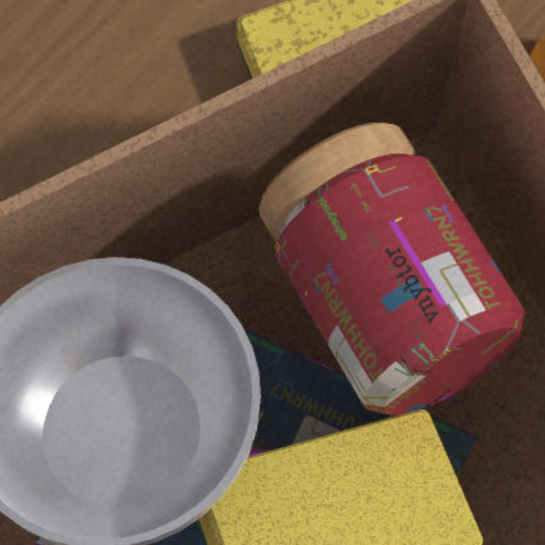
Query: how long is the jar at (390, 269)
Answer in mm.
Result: ~110 millimetres
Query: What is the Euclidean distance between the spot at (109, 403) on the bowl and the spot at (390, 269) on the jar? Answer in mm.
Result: ~123 millimetres
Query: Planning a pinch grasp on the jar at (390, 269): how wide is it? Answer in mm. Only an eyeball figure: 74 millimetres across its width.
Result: ~69 millimetres
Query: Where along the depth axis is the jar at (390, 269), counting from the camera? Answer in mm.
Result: ~781 millimetres
